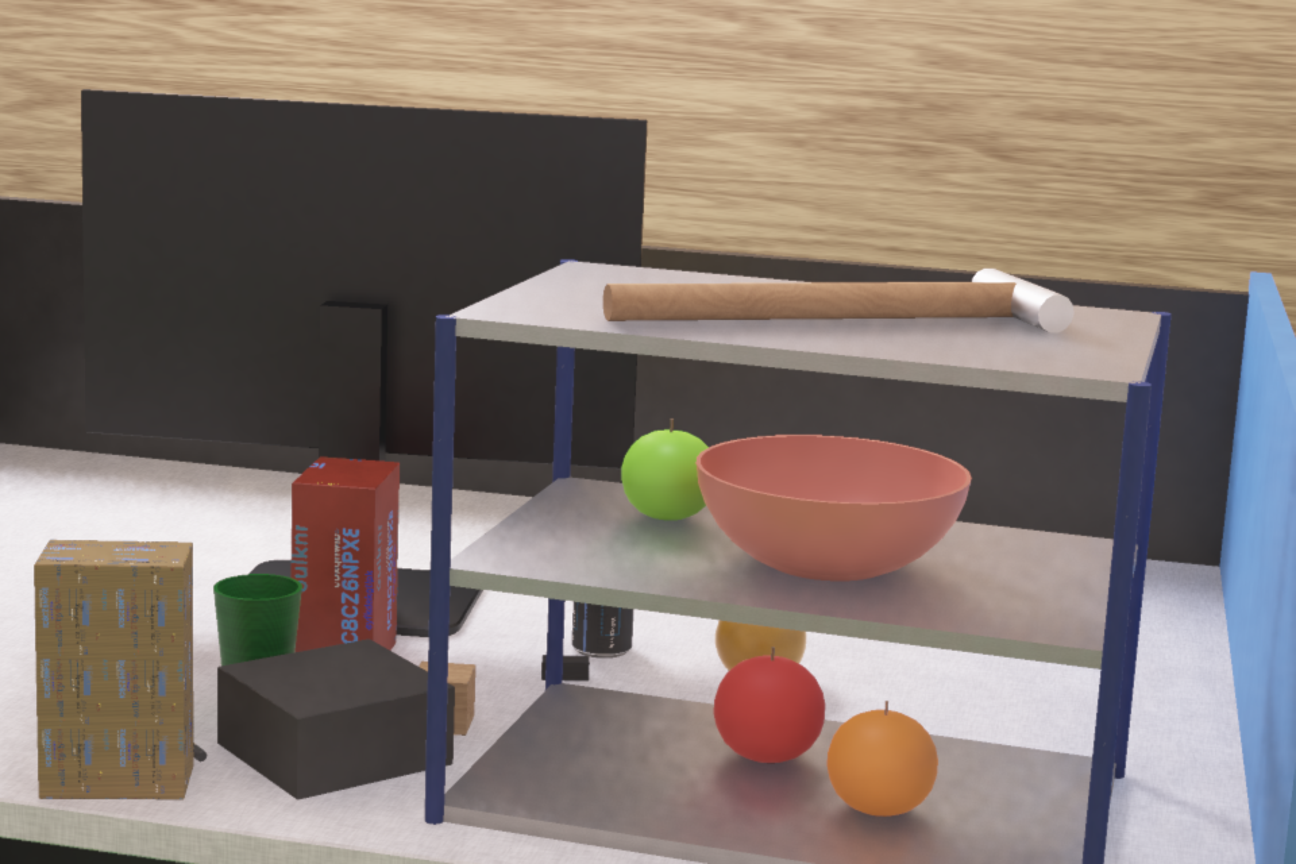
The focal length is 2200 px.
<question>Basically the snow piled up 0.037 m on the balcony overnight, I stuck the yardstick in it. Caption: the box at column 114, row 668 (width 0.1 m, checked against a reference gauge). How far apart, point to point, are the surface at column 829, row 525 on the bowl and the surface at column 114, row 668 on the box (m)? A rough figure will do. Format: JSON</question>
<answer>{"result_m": 0.5}</answer>
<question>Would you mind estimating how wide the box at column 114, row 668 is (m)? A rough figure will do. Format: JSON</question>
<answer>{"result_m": 0.1}</answer>
